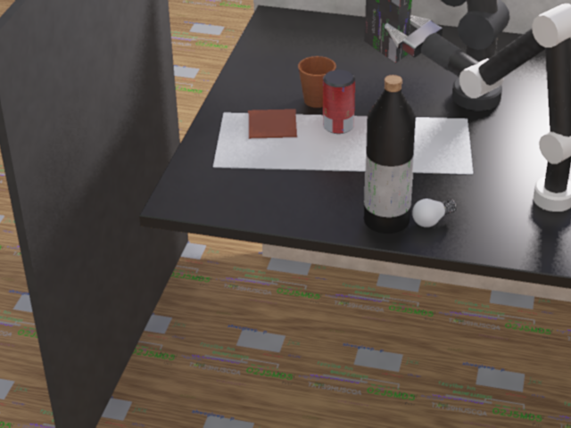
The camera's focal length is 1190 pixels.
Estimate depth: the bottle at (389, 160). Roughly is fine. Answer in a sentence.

The distance from the camera to the bottle at (389, 160) is 2.1 metres.

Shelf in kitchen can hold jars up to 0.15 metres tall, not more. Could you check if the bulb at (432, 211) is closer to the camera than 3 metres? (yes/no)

Yes

